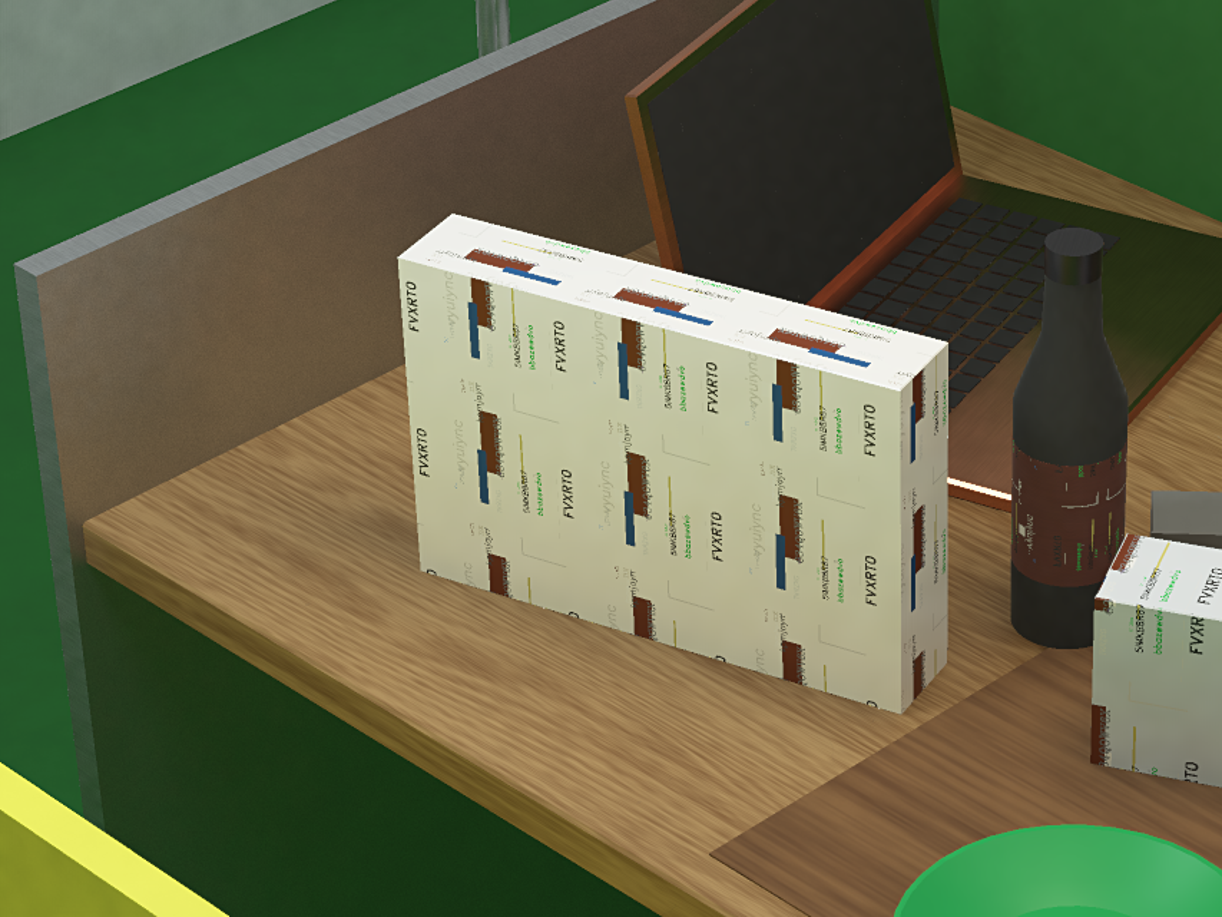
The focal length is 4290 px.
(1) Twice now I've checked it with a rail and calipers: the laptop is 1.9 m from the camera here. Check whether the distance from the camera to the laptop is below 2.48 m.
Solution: Yes.
